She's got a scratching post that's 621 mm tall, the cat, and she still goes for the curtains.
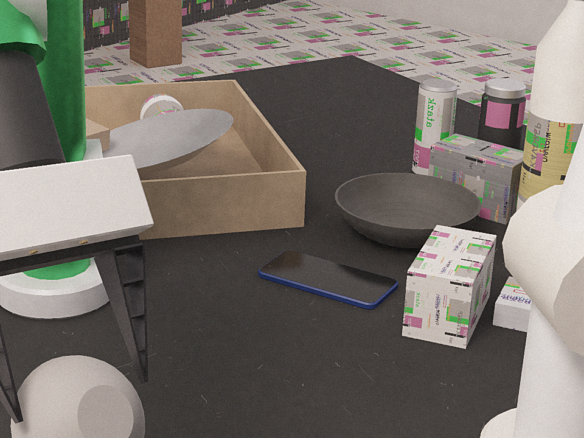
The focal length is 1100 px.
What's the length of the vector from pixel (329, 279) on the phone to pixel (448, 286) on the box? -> I'd say 178 mm.
